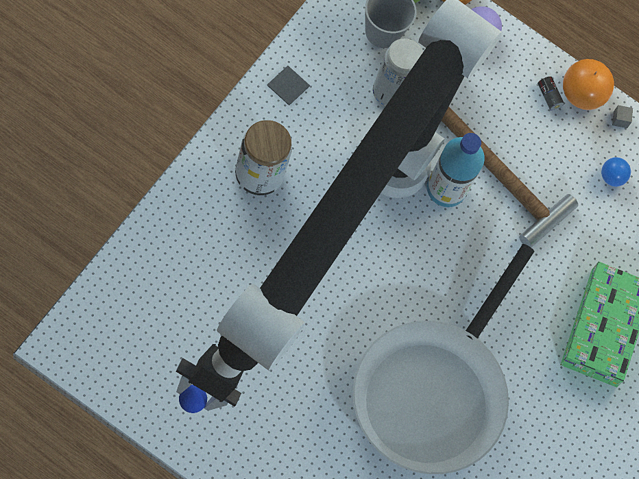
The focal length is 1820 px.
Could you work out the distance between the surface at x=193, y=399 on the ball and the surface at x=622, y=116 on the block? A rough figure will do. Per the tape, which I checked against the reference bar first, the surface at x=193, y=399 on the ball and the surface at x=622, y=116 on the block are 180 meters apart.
About 0.9 meters, going by the photo. Is 180 meters a typo?
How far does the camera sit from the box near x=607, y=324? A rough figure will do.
2.8 meters
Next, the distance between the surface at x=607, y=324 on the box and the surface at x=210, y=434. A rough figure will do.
0.6 meters
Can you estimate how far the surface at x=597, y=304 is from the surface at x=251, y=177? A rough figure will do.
0.6 meters
